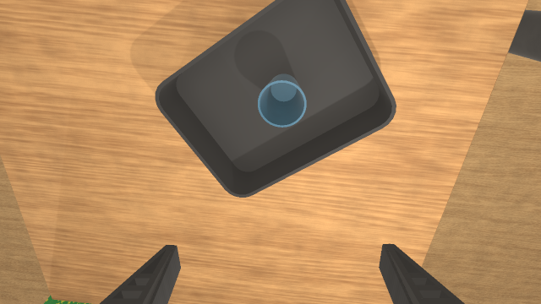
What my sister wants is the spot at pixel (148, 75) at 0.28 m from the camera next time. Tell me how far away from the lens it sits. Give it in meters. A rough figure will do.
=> I'd say 0.51 m.
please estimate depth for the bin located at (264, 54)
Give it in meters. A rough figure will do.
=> It's 0.48 m away.
